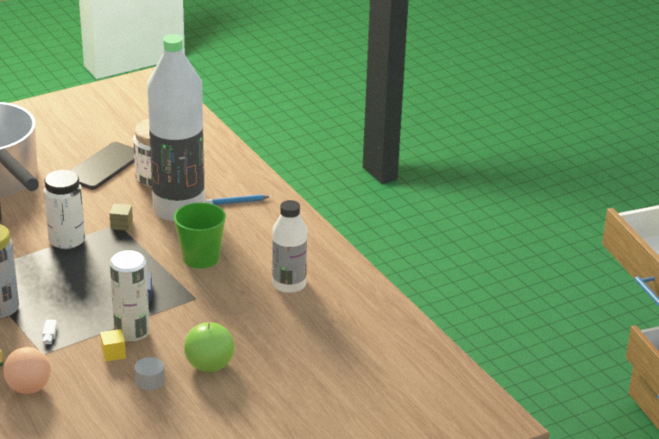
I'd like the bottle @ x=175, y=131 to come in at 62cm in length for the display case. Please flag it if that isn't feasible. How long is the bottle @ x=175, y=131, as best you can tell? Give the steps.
Depth ≈ 254.9 cm
Edges: (172, 34), (180, 207)
Size in the image = √((180 − 172)² + (207 − 34)²) = 173 px
Focal length ≈ 1590 px
Actual size = depth × size in the image / focal length = 254.9 × 173 / 1590 = 27.7 cm
